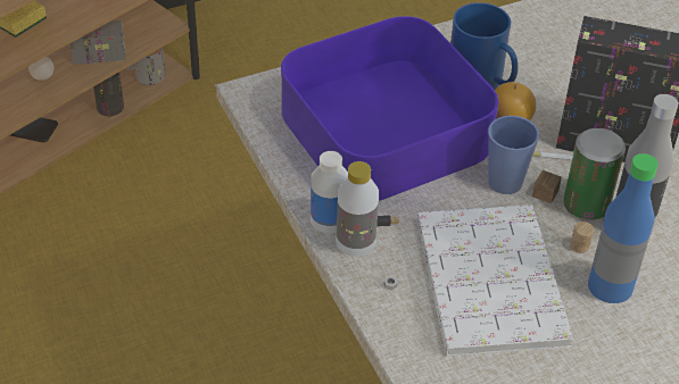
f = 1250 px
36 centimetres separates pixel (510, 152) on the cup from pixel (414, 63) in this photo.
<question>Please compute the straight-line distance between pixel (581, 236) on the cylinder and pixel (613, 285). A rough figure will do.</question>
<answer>Approx. 10 centimetres</answer>
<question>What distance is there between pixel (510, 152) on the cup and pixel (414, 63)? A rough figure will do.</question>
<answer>36 centimetres</answer>
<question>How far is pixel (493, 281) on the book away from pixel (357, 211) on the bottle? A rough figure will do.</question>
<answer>Approx. 22 centimetres</answer>
